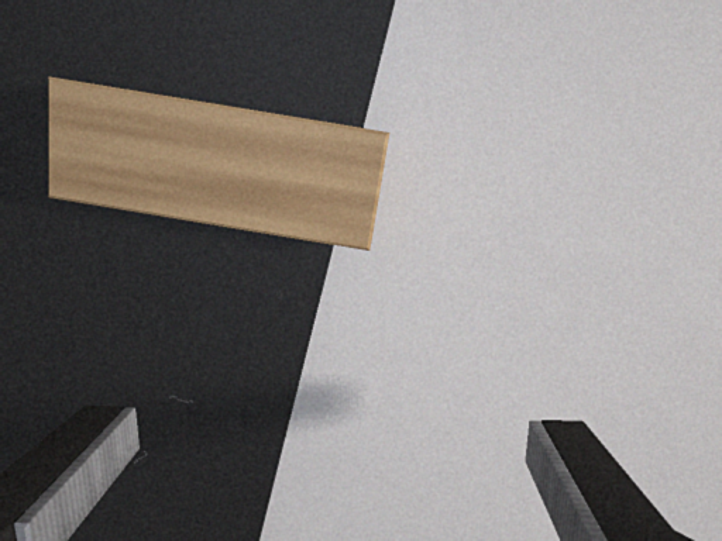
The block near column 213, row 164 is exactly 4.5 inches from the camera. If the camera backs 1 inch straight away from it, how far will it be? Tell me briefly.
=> Going by the figure you gave, it's 5.5 inches.
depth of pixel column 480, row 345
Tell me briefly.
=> It's 5.4 inches away.
